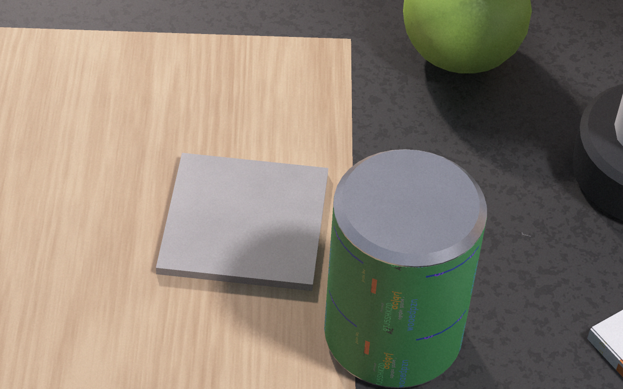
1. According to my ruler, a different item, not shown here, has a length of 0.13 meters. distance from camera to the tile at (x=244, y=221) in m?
0.813 meters
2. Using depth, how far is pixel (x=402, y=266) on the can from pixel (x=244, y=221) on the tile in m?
0.165 meters
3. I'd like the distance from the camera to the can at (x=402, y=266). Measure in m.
0.669 meters
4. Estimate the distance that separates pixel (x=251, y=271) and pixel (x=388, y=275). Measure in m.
0.133 meters
